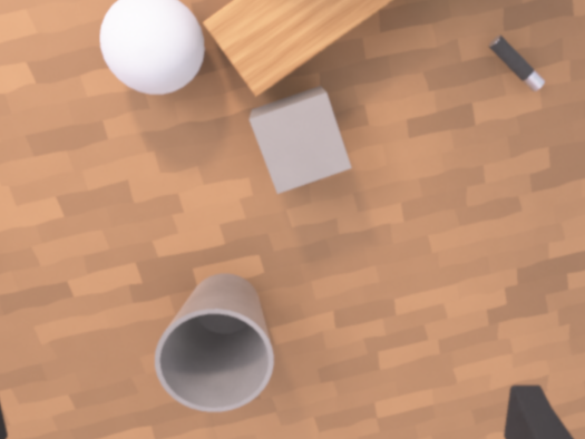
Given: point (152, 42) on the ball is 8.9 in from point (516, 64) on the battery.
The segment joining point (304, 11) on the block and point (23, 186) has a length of 8.4 in.
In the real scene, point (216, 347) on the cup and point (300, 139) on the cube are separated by 6.4 in, point to point.
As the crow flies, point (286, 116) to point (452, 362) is 9.4 in.
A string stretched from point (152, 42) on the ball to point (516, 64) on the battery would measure 8.9 in.
